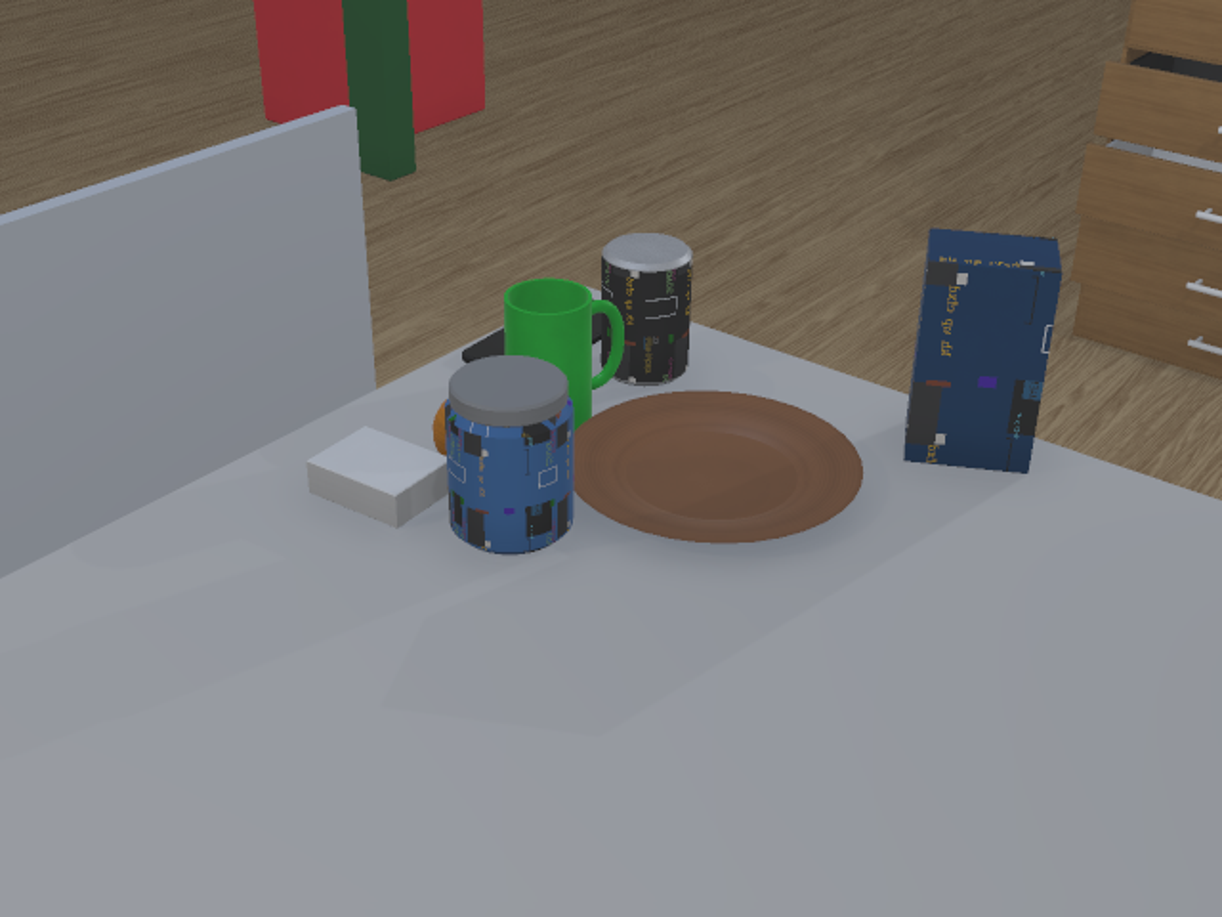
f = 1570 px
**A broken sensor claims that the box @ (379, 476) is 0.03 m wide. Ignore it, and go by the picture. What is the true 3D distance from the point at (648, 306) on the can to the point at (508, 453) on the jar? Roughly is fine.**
Approximately 0.27 m

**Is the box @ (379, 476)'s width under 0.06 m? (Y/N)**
N

